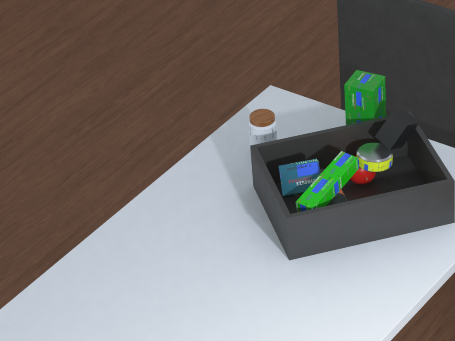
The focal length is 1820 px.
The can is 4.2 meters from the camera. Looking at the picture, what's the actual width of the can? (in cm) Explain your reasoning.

Distance = 420.0 cm (your figure)
Edge pixels: (358, 157), (392, 157)
Size in pixels = 392 - 358 = 34 px
Real size = distance * size in pixels / focal length = 420.0 * 34 / 1820 = 7.8 cm
